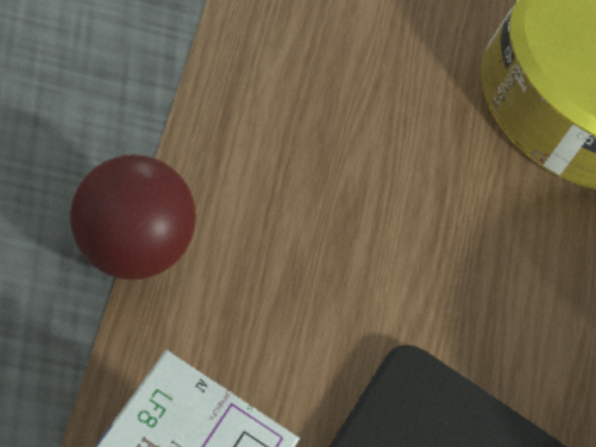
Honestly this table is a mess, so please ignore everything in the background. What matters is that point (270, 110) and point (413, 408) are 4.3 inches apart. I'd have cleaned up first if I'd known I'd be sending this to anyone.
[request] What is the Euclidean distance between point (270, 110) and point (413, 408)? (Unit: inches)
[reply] 4.3 inches.
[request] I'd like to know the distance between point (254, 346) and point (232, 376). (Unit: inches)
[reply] 0.5 inches.
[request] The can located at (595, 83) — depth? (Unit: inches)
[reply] 23 inches.
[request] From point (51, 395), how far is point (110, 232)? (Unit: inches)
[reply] 1.7 inches.
